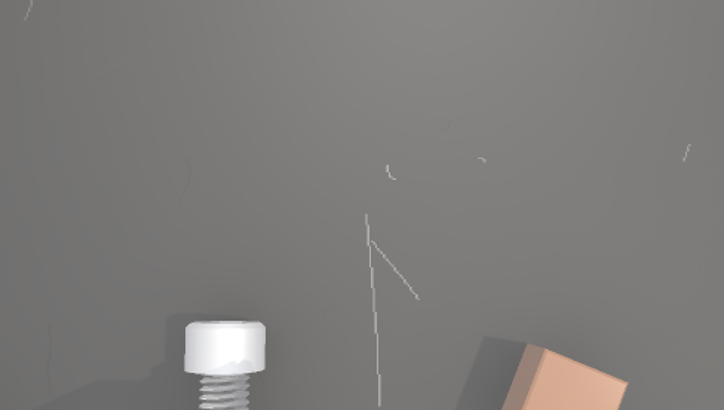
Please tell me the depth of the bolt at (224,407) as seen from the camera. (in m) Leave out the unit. 0.189
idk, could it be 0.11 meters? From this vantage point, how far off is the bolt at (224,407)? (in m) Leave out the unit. 0.189
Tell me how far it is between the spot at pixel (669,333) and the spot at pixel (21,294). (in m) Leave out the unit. 0.22
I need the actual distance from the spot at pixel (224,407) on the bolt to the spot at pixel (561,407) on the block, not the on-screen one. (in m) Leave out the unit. 0.101
